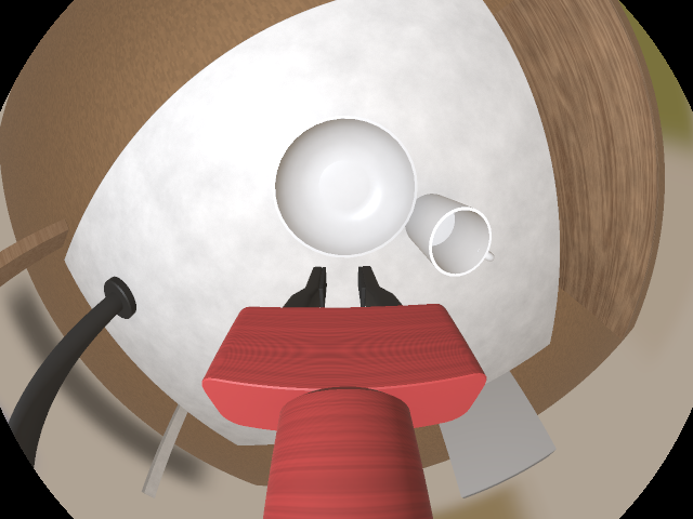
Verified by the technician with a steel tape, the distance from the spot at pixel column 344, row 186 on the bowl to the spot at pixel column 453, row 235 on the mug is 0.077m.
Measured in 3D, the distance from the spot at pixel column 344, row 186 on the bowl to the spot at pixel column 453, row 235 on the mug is 0.077m.
